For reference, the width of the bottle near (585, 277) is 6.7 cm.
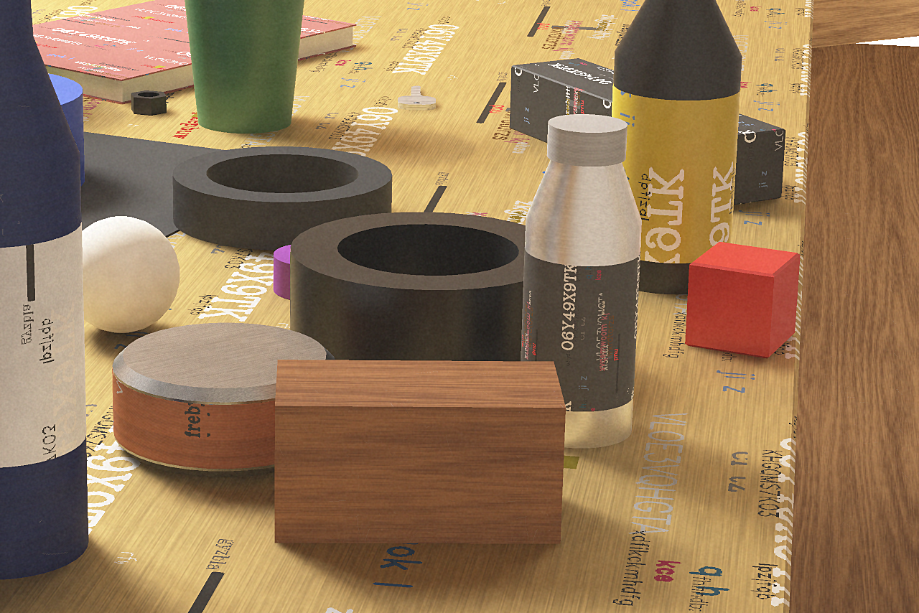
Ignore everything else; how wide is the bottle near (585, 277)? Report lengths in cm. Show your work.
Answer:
Real size = 6.7 cm (given)
No estimate is needed, so the answer is 6.7 cm.
